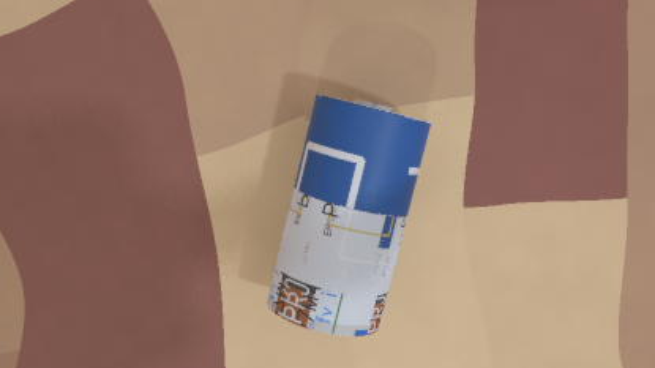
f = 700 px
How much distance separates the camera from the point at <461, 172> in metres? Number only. 0.219
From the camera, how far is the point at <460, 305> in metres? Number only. 0.226
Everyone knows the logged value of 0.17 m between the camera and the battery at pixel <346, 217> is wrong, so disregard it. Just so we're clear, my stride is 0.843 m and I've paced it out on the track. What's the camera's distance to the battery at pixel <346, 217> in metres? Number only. 0.182
